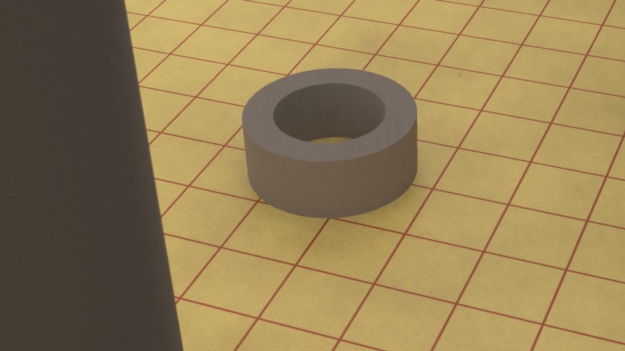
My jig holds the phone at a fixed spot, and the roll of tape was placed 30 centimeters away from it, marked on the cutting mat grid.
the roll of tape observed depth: 30 centimeters
